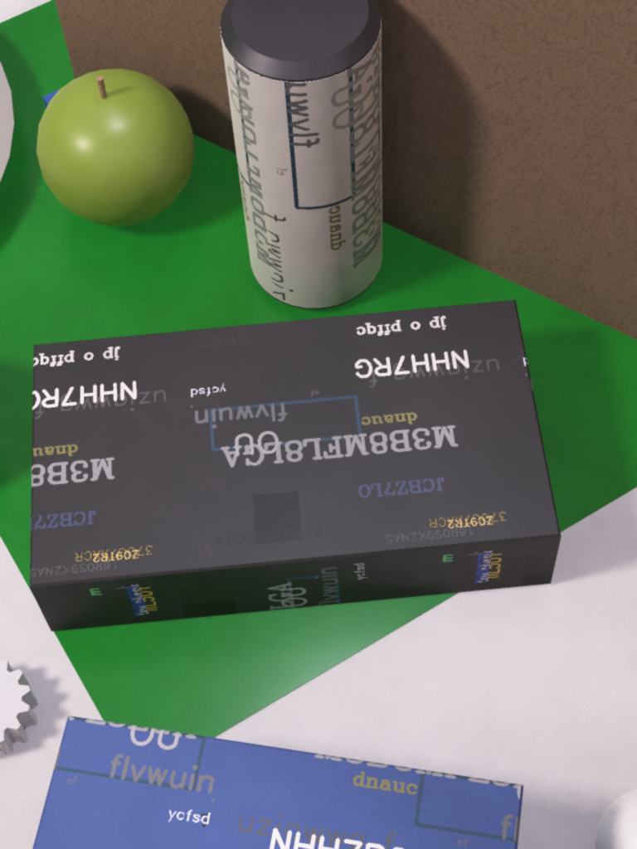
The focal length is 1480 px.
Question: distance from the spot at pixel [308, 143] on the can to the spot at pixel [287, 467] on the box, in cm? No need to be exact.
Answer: 11 centimeters

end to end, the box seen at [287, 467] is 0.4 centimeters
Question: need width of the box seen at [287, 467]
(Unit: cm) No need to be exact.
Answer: 10 centimeters

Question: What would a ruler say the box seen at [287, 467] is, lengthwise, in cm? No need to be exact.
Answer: I think there's been a mix-up: it looks like 18 centimeters, not 0.4 centimeters.

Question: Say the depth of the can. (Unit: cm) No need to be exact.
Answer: 50 centimeters

